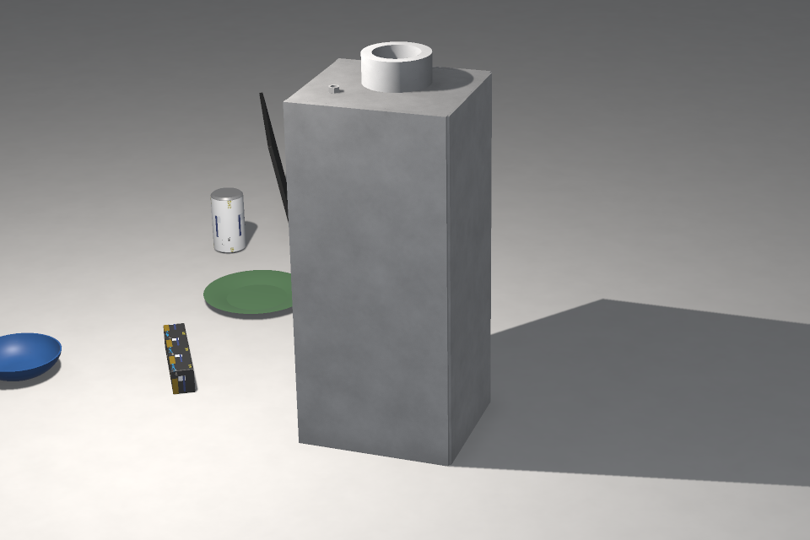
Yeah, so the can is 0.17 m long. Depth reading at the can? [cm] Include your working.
Actual size: about 17.0 cm (given)
Edge pixels: (226, 187), (230, 253)
Apparent size = sqrt((230 - 226)^2 + (253 - 187)^2) = 66 px
Focal length: about 1720 px
Depth = focal length * actual size / apparent size = 1720 * 17.0 / 66 = 443.0 cm
